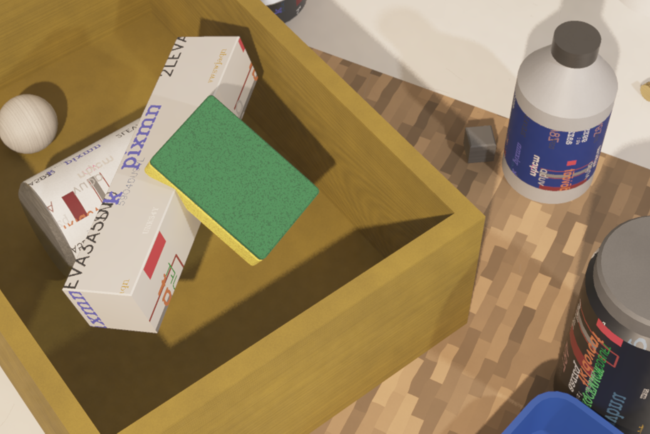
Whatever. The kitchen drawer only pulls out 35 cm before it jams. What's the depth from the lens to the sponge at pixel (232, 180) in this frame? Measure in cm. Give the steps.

Real size ≈ 8.8 cm
Edges: (176, 131), (288, 229)
Size in pixels = √((288 - 176)² + (229 - 131)²) = 149 px
Focal length ≈ 1200 px
Depth = focal length · real size / size in pixels = 1200 · 8.8 / 149 = 70.9 cm
